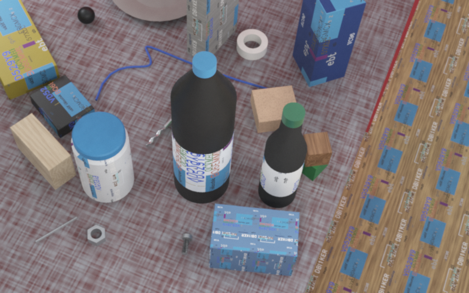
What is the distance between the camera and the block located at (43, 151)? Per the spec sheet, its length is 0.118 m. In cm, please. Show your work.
Actual size ≈ 11.8 cm (your figure)
Opposite edges: (18, 121), (69, 179)
Size in pixels = √((69 − 18)² + (179 − 121)²) = 77 px
Focal length ≈ 750 px
Depth = focal length × actual size ÷ size in pixels = 750 × 11.8 ÷ 77 = 114.9 cm
